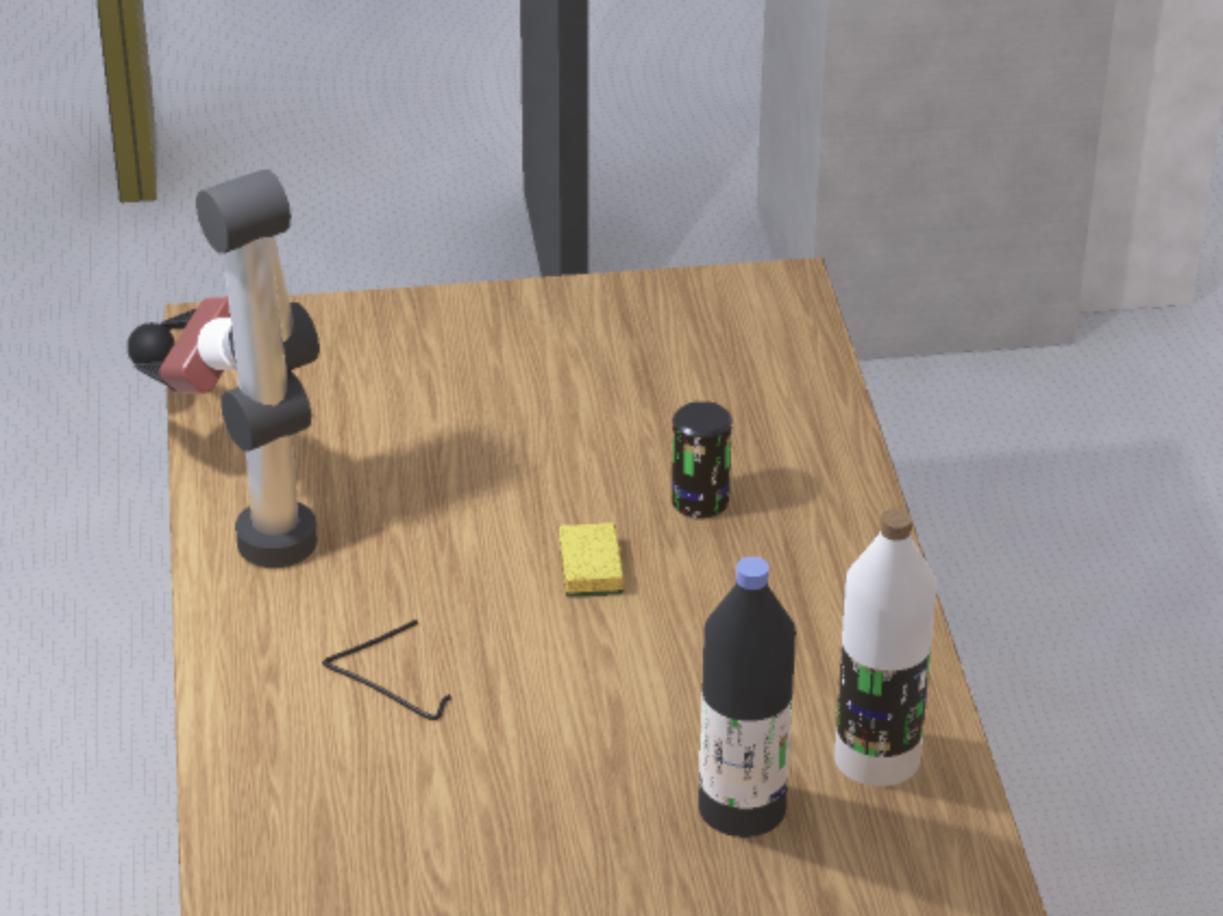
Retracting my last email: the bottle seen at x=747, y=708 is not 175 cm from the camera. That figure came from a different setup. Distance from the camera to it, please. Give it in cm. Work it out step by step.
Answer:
Physical size ≈ 8.4 cm
Edge pixels: (704, 695), (791, 698)
Size in the image = √((791 - 704)² + (698 - 695)²) = 87 px
Focal length ≈ 3000 px
Distance from the camera = focal length × physical size / size in the image = 3000 × 8.4 / 87 = 289.7 cm
